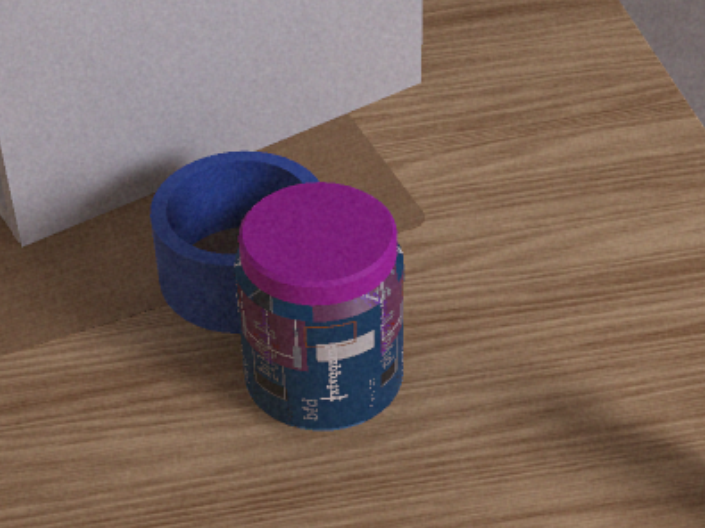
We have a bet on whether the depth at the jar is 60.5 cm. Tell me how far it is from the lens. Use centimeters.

65.7 cm.

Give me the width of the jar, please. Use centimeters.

7.6 cm.

